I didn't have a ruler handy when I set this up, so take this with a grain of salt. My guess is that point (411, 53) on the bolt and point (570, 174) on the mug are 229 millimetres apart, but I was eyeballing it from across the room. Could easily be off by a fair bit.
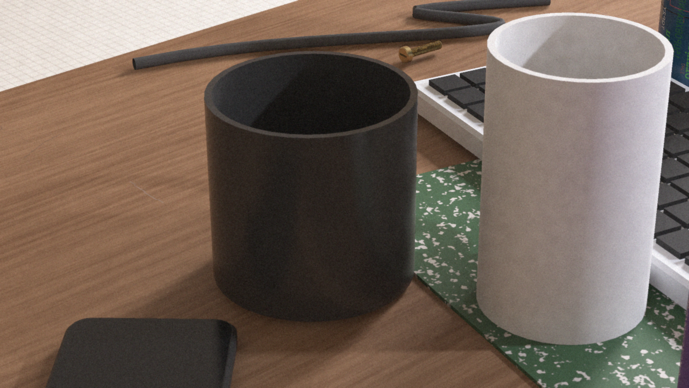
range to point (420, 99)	769 millimetres.
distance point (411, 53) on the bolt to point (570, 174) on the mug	302 millimetres.
